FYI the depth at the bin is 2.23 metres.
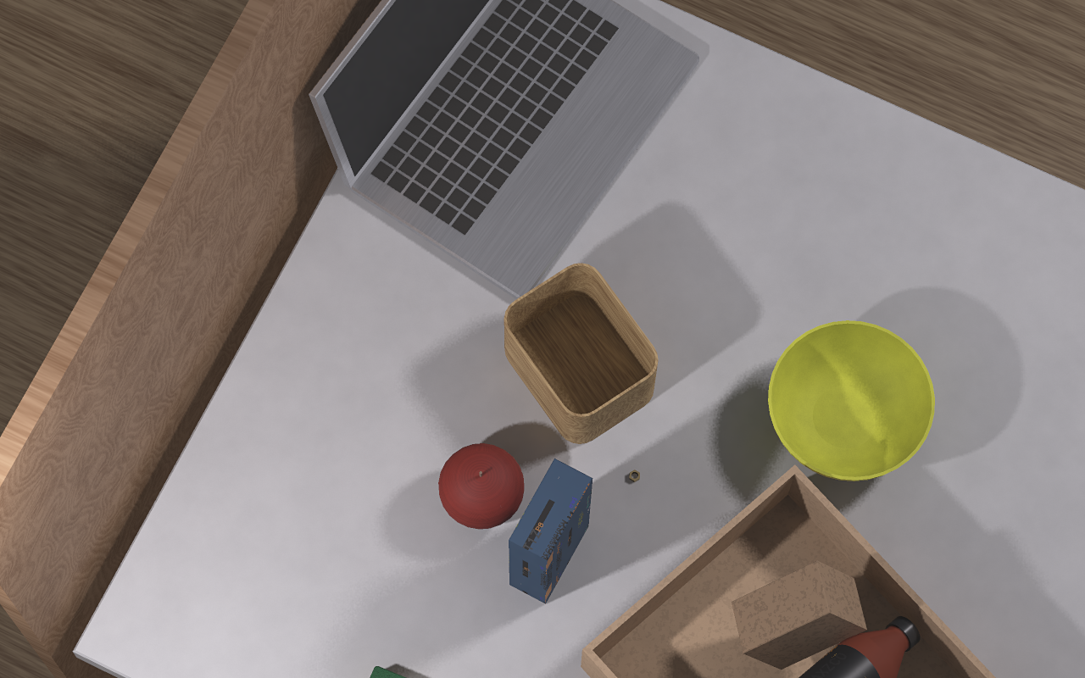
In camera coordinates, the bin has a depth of 2.23 metres.
